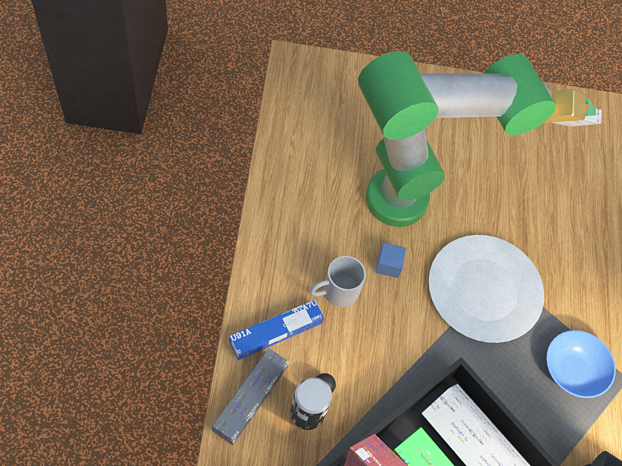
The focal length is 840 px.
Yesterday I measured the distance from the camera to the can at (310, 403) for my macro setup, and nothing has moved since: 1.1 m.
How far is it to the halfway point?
0.55 m.
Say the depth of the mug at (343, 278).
1.28 m.
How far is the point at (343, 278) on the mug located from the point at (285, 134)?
0.28 m.
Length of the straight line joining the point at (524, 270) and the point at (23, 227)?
1.13 m.
